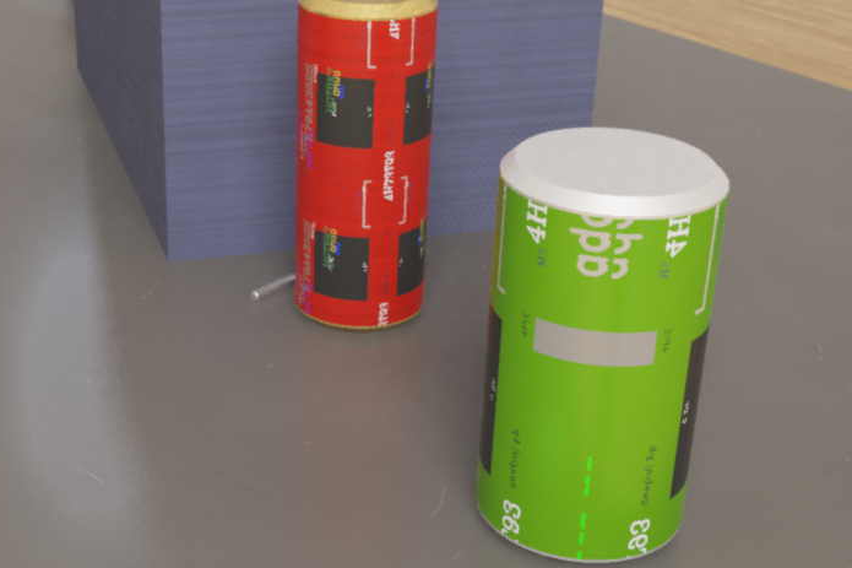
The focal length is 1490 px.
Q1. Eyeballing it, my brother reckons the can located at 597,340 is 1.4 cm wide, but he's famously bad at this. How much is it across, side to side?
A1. Around 6.4 cm, I'd say.

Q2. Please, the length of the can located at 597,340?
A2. around 13.2 cm

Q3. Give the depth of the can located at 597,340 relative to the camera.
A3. It's roughly 42.2 cm from the lens.

